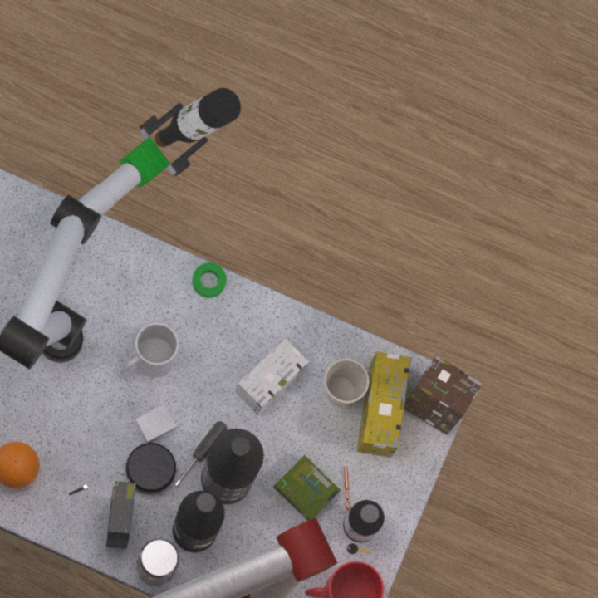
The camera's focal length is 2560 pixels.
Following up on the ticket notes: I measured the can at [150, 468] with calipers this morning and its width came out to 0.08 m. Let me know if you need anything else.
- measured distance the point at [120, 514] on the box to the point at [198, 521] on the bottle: 0.13 m
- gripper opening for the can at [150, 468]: 0.08 m
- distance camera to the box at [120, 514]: 3.96 m
